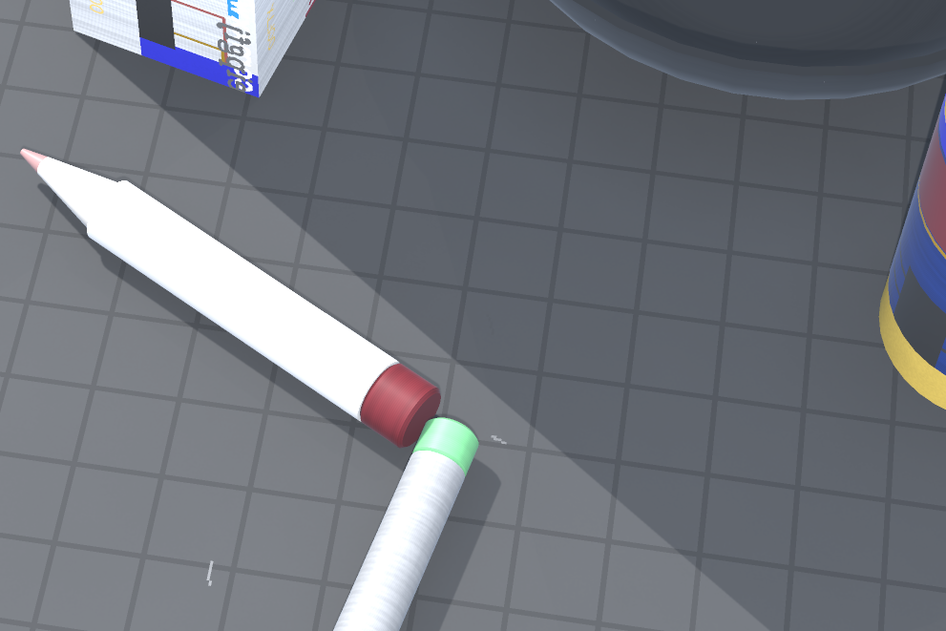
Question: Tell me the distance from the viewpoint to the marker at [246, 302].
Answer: 690 millimetres

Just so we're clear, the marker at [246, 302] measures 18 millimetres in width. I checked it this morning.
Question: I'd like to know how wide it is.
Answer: 18 millimetres

